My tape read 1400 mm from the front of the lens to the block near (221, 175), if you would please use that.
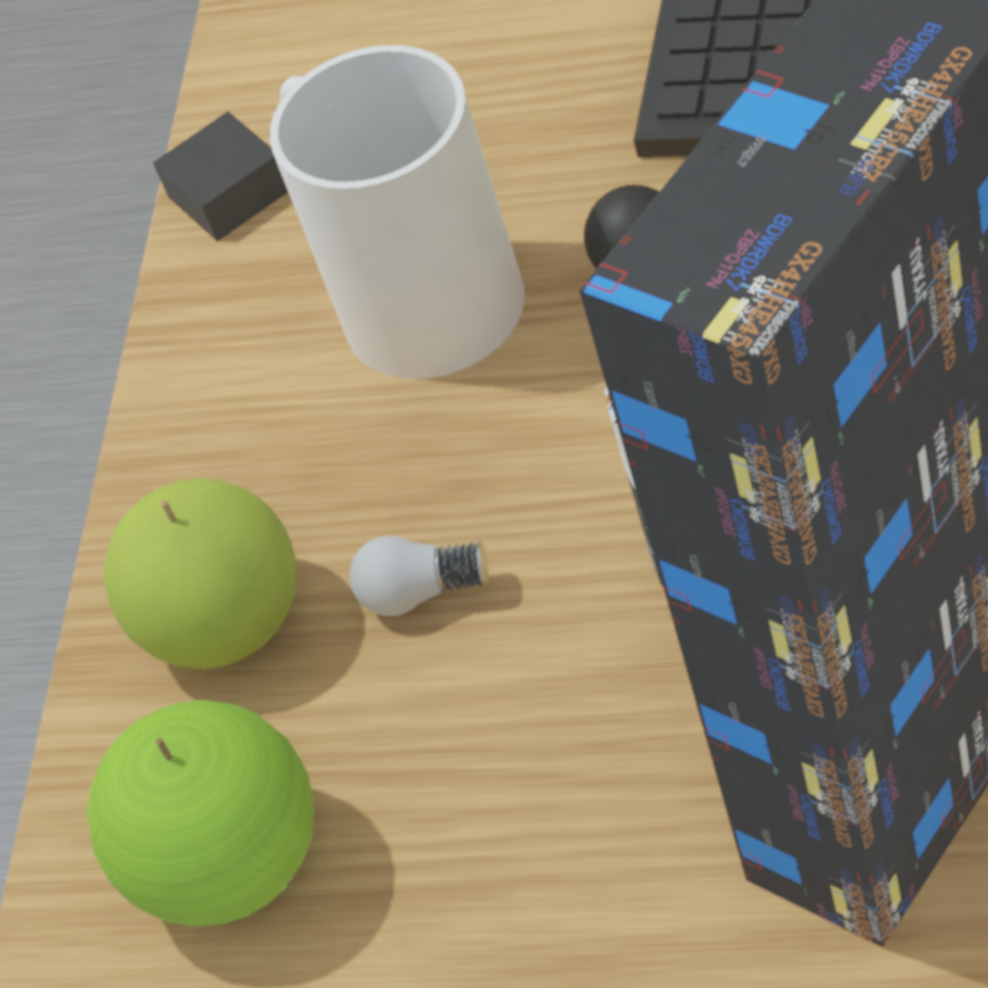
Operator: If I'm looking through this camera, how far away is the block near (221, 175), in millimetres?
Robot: 1400 mm
